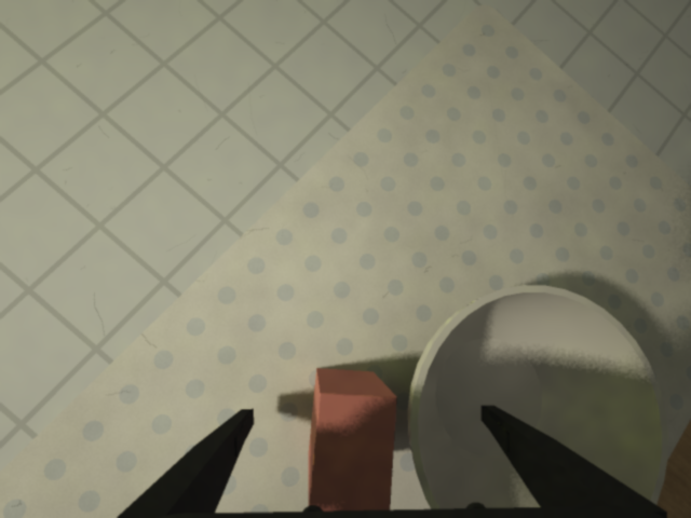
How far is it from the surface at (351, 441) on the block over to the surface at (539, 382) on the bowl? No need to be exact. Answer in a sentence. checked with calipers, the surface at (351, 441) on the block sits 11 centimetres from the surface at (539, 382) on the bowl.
The answer is 11 centimetres.

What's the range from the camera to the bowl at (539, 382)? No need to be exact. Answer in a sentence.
The camera is 16 centimetres from the bowl at (539, 382).

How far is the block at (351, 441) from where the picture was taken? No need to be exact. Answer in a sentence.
The camera is 11 centimetres from the block at (351, 441).

